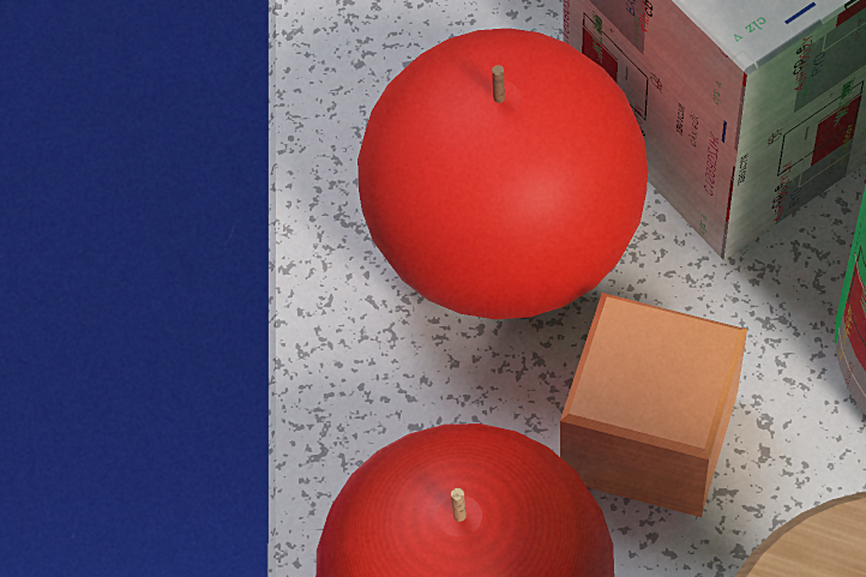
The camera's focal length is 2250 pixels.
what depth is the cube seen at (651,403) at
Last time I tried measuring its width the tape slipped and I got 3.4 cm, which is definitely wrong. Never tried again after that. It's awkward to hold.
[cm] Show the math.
Actual size ~ 3.4 cm
Endpoints: (572, 383), (726, 424)
Apparent size = sqrt((726 - 572)**2 + (424 - 383)**2) = 159 px
Distance from the camera = focal length * actual size / apparent size = 2250 * 3.4 / 159 = 48.1 cm
